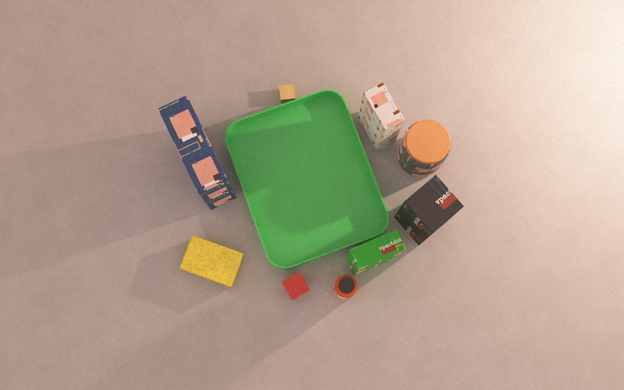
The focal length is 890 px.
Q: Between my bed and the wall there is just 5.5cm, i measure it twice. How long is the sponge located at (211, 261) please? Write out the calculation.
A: Depth ≈ 168.7 cm
Edge pixels: (185, 251), (238, 270)
Apparent span = √((238 - 185)² + (270 - 251)²) = 56 px
Physical span = depth · apparent span / focal length = 168.7 · 56 / 890 = 10.6 cm
